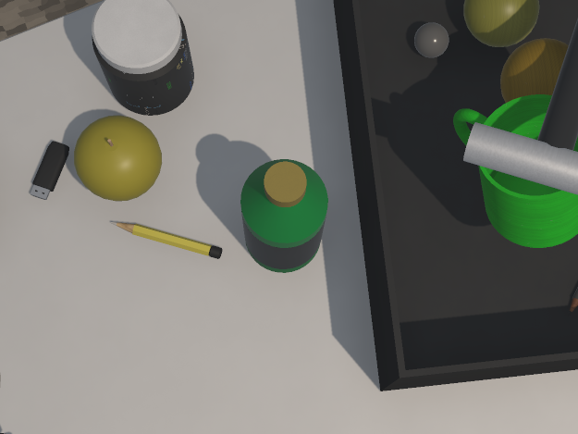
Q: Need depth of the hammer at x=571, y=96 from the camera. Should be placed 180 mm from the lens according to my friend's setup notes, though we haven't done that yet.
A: 621 mm
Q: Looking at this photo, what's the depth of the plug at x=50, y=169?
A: 796 mm
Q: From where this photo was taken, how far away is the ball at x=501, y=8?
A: 784 mm
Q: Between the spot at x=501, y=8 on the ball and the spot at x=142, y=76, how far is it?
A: 309 mm
